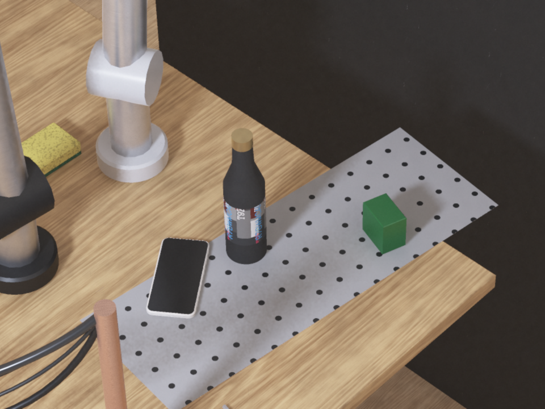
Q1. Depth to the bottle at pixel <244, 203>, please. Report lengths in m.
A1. About 2.86 metres.

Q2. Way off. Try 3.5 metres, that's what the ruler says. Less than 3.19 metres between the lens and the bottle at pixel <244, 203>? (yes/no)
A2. No.

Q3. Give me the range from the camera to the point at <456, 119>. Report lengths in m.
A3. About 4.17 metres.

